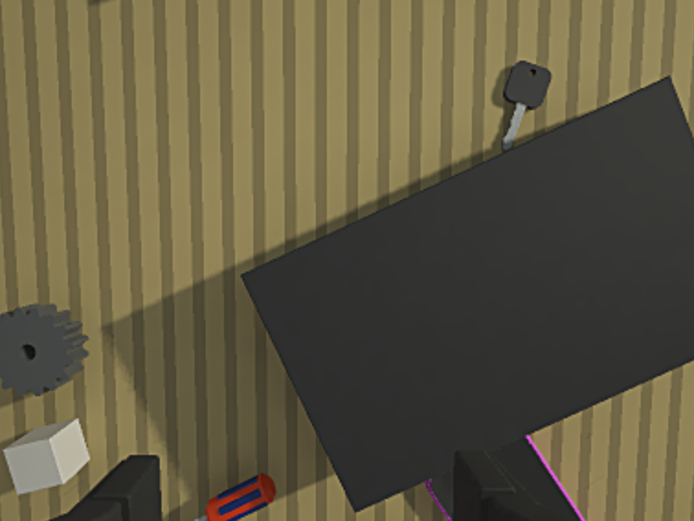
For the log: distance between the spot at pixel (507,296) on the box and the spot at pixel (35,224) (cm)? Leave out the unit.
26.9
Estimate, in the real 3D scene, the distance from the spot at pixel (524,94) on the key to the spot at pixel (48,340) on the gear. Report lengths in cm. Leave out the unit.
30.7
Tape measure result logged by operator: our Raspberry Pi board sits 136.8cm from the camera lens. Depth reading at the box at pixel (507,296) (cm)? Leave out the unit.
21.4
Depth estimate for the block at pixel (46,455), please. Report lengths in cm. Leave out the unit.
21.5
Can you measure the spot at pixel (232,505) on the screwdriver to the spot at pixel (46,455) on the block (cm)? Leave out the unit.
10.6
